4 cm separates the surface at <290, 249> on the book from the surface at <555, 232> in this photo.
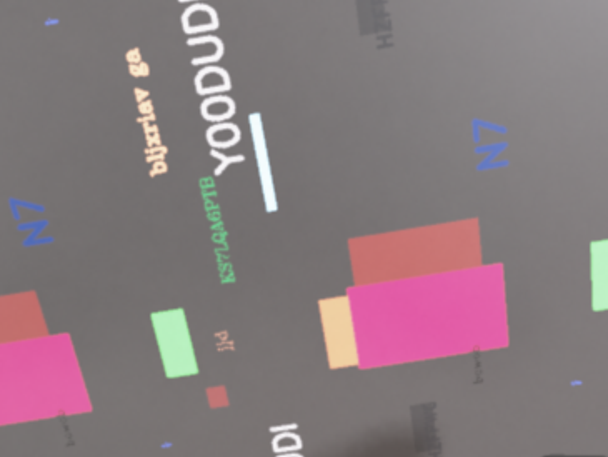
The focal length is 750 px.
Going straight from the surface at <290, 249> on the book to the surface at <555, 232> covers 4 cm.
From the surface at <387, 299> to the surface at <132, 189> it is 4 cm.
